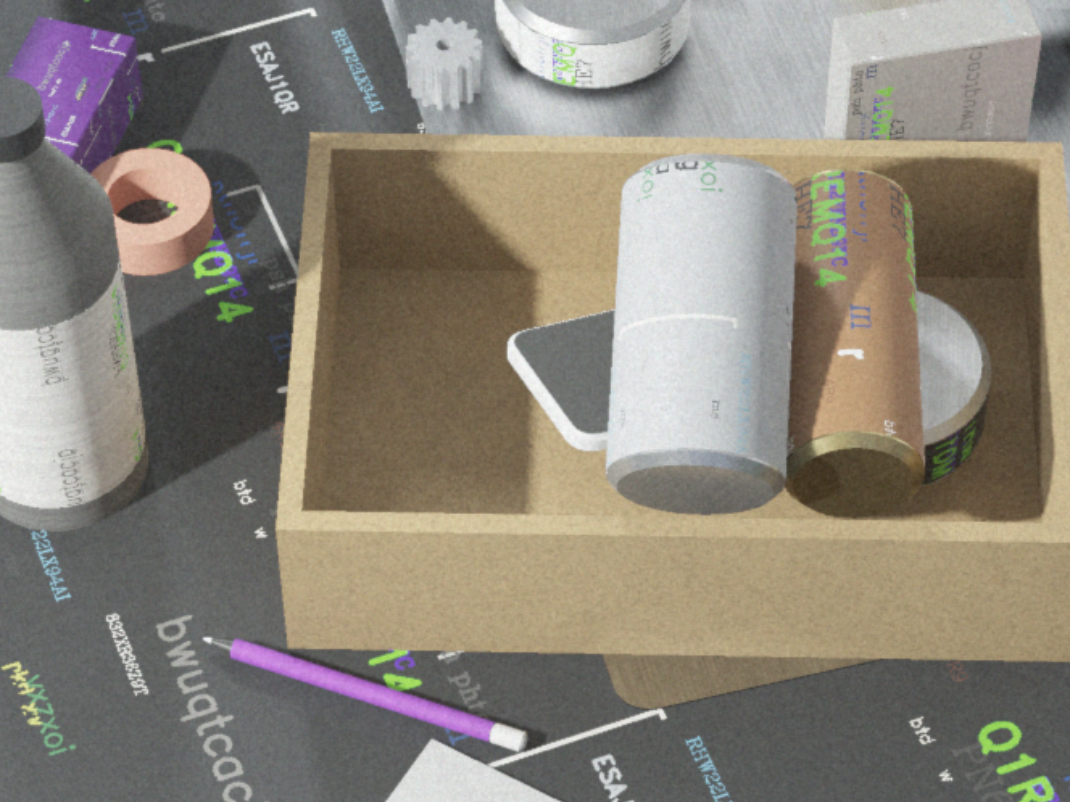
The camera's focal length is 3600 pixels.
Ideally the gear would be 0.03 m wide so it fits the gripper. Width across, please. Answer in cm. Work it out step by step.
Depth ≈ 154.3 cm
Endpoints: (406, 63), (482, 63)
Size in the image = 482 - 406 = 76 px
Physical size = depth * size in the image / focal length = 154.3 * 76 / 3600 = 3.3 cm
